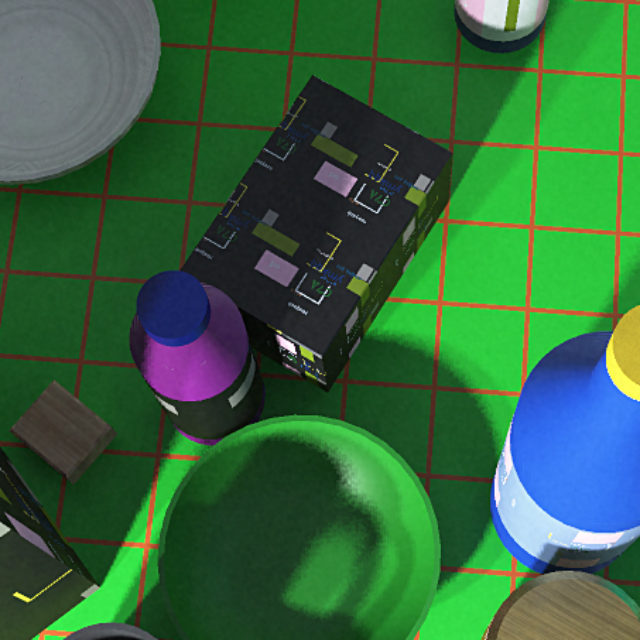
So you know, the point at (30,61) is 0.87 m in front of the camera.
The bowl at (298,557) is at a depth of 0.786 m.
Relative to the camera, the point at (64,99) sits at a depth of 0.863 m.
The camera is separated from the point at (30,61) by 0.87 m.
